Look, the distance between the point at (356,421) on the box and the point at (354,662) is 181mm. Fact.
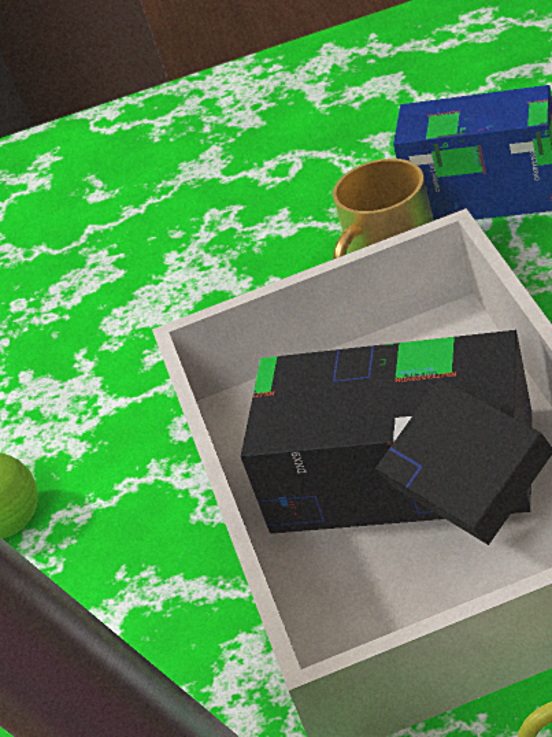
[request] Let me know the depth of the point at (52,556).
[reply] 1007mm.
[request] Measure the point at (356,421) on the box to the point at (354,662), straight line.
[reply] 181mm.
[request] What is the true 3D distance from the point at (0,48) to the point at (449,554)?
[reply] 1348mm.
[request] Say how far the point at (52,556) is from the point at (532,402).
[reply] 337mm.
